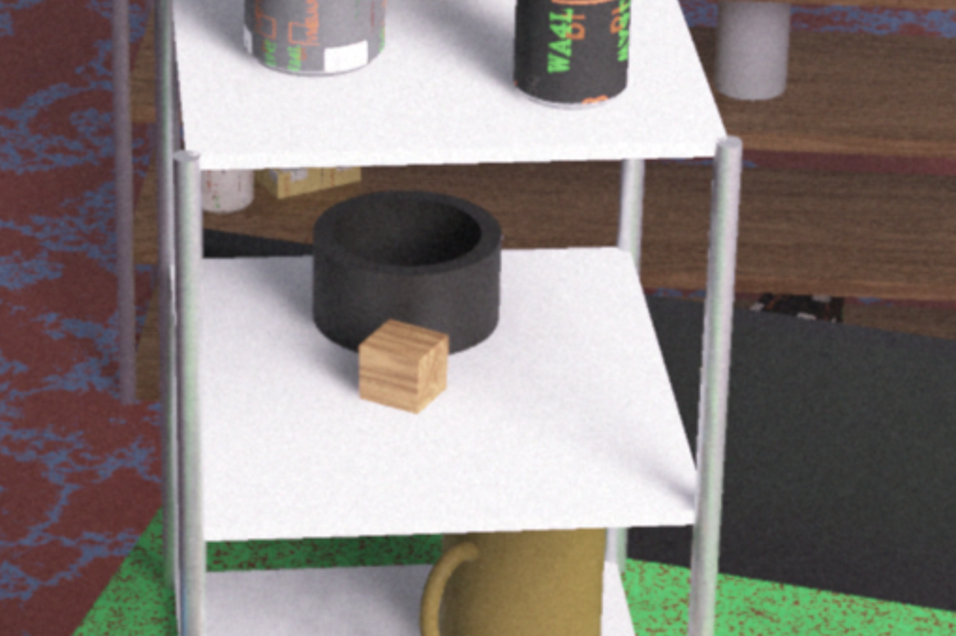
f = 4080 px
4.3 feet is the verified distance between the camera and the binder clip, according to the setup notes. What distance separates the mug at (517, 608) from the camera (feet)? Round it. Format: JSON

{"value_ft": 7}

